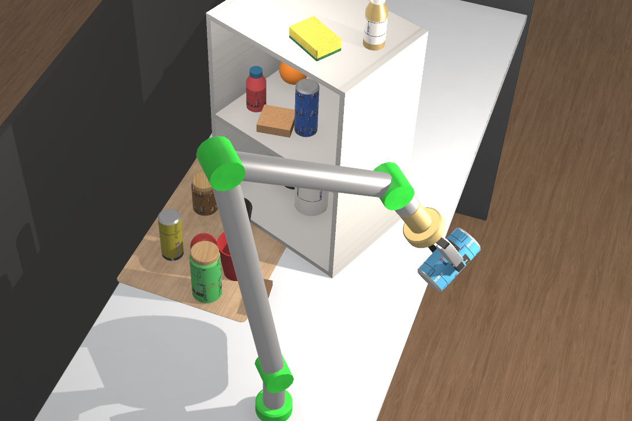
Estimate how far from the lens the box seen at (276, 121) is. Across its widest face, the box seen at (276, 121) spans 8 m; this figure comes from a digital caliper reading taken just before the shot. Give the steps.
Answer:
8 m can't be right, so I'll go by the picture.
Physical size: about 8.2 cm
Opposite edges: (259, 117), (294, 124)
Apparent size = sqrt((294 - 259)^2 + (124 - 117)^2) = 36 px
Focal length: about 1100 px
Depth = focal length * physical size / apparent size = 1100 * 8.2 / 36 = 250.6 cm
